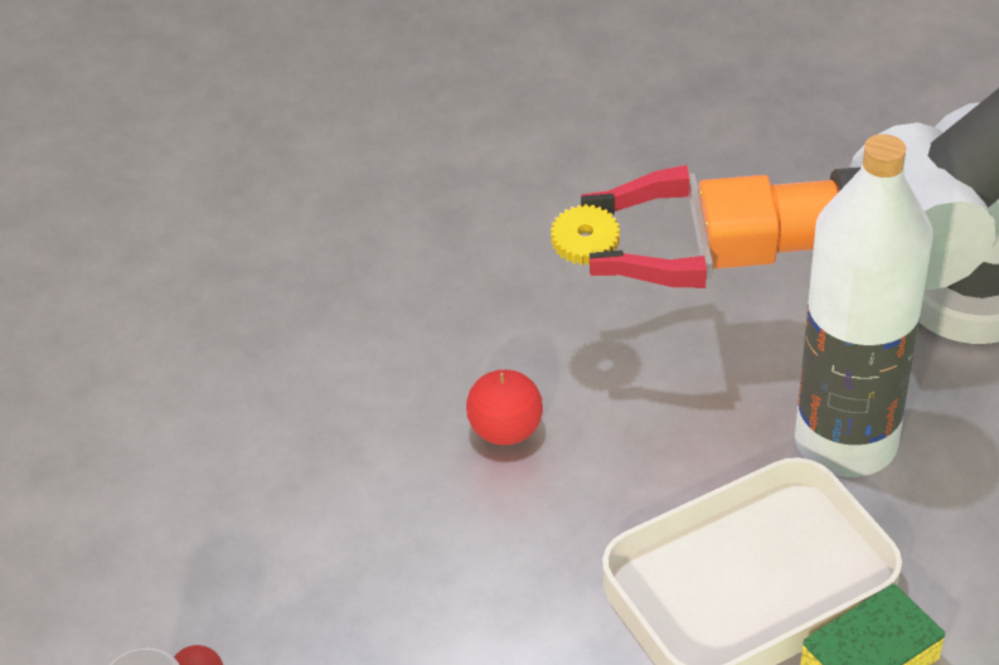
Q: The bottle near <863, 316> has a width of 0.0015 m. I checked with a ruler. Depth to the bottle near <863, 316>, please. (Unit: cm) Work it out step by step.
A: 0.0015 m can't be right, so I'll go by the picture.
Real size ~ 8.6 cm
Opposite edges: (809, 296), (920, 314)
Size in the image = sqrt((920 - 809)**2 + (314 - 296)**2) = 112 px
Focal length ~ 1770 px
Distance = focal length * real size / size in the image = 1770 * 8.6 / 112 = 135.9 cm
